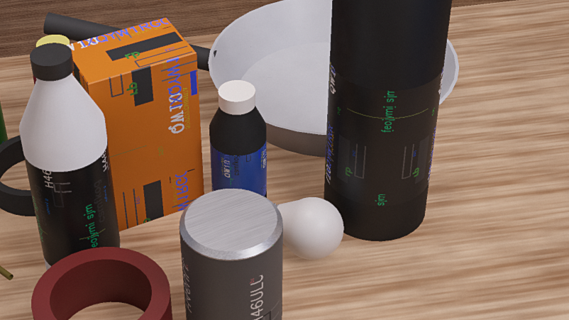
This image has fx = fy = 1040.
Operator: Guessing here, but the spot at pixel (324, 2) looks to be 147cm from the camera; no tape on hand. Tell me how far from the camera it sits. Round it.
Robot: about 111cm
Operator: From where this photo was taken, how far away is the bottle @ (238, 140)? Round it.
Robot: about 85cm
